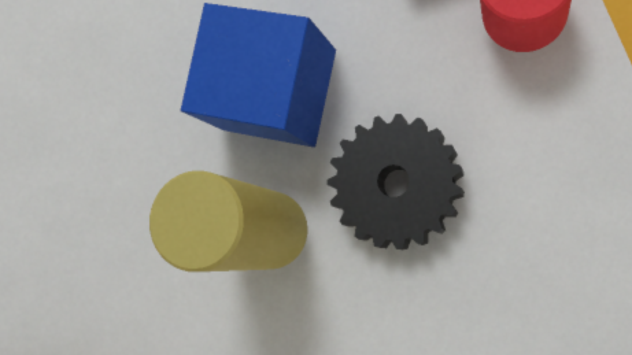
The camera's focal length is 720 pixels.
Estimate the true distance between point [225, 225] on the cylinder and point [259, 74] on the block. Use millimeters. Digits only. 73
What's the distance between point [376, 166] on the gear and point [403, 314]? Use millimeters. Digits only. 68
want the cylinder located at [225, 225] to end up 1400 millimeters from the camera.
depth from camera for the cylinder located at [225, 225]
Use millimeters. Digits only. 255
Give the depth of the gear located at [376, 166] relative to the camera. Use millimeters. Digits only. 310
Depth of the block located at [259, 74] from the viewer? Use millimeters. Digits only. 297
